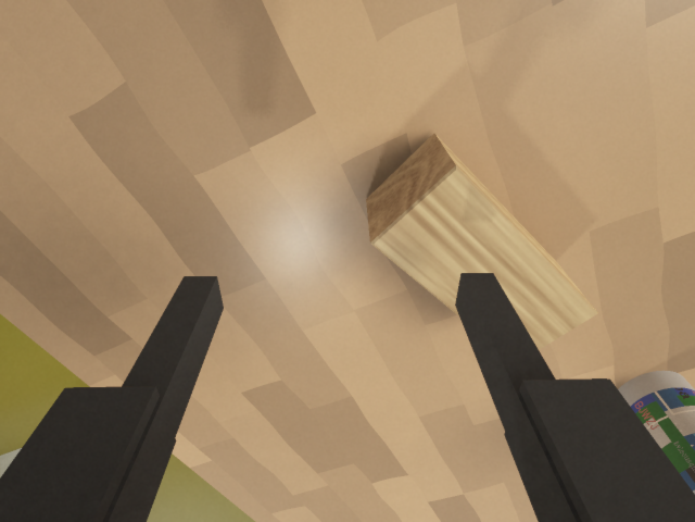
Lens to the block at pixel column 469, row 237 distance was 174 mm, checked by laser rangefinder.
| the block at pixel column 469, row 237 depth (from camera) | 174 mm. |
